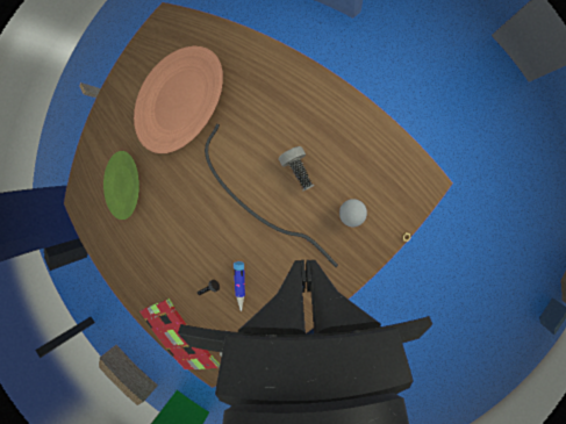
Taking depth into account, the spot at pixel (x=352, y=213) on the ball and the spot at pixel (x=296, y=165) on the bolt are 101 mm apart.
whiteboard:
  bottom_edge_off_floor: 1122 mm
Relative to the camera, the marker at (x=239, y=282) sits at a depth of 340 mm.
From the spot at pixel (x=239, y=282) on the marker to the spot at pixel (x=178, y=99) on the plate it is 365 mm.
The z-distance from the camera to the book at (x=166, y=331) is 419 mm.
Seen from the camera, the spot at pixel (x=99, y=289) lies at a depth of 1616 mm.
